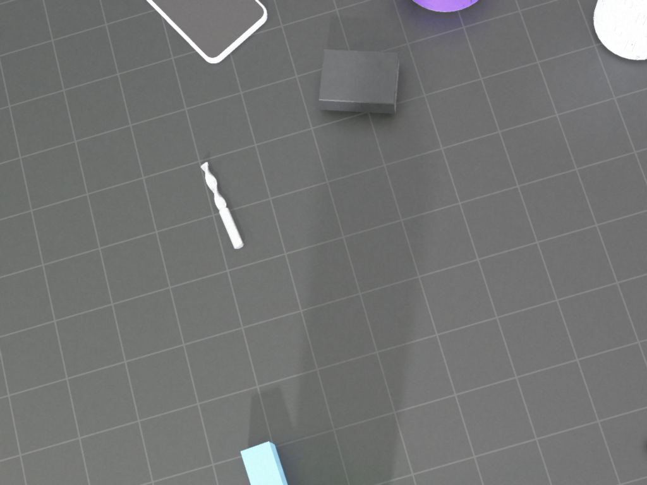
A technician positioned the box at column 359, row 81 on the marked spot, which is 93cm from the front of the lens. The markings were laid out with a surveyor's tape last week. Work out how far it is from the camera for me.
93cm

